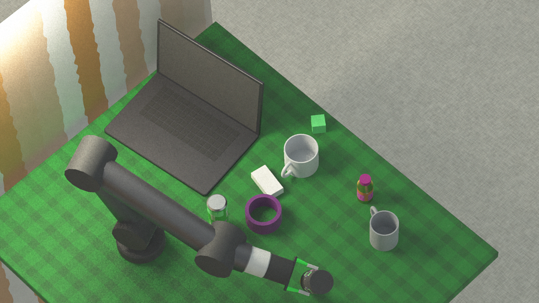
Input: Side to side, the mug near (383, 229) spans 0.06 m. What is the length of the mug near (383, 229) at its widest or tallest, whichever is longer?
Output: 0.08 m
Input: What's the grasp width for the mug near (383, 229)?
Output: 0.06 m
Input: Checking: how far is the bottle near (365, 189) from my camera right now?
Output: 4.22 m
